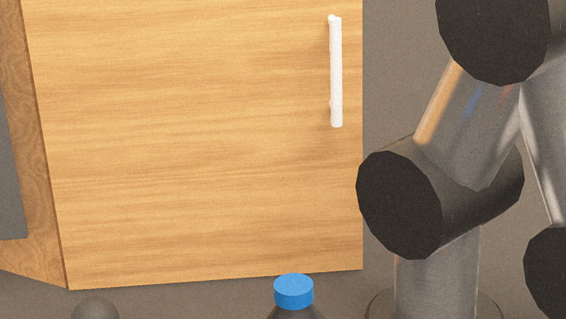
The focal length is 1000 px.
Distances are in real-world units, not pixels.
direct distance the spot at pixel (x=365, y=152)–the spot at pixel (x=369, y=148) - 12 millimeters
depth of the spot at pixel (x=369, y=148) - 1330 millimeters
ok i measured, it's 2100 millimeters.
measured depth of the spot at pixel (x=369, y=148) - 2100 millimeters
